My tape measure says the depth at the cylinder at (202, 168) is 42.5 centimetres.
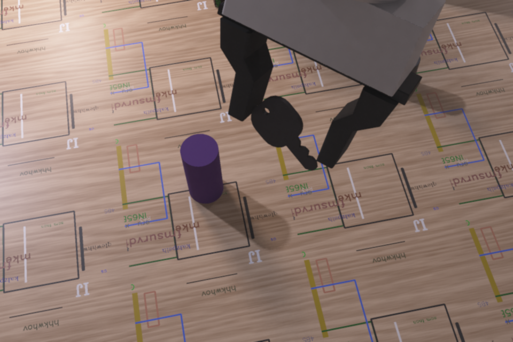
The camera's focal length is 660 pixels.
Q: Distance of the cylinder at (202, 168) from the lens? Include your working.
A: Depth: about 42.5 cm (from the question)
So the depth is 42.5 cm.
